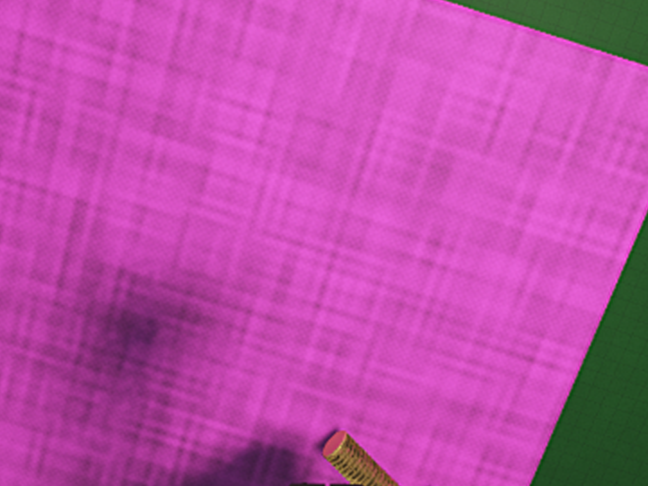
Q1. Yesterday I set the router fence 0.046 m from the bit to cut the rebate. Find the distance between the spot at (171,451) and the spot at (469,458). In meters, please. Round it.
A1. 0.12 m

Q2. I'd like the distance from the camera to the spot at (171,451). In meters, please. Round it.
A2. 0.26 m

